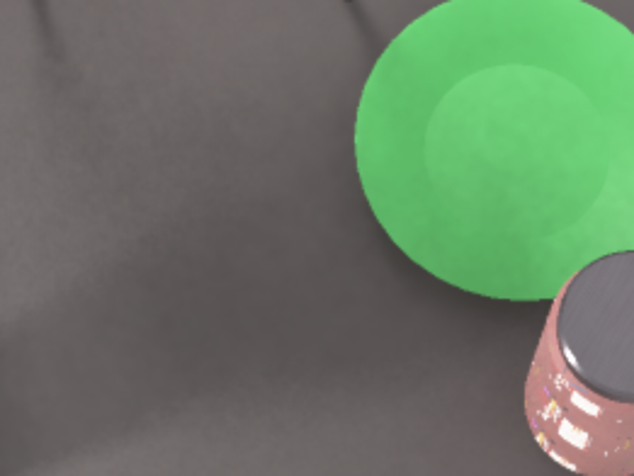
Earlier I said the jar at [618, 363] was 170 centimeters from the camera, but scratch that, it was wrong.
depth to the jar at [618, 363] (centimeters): 300
